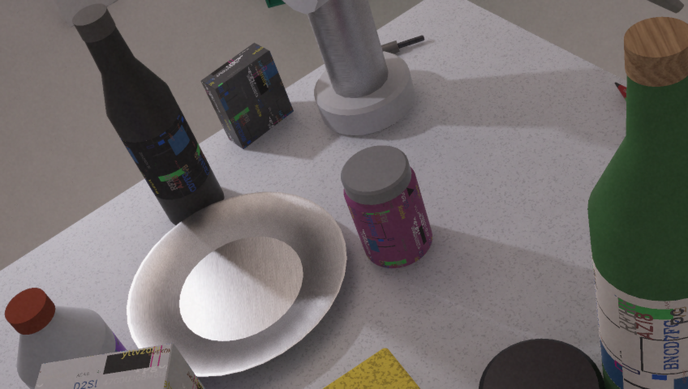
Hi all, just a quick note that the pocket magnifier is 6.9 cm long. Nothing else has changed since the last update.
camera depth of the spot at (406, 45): 94 cm
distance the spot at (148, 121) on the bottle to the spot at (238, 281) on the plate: 16.2 cm
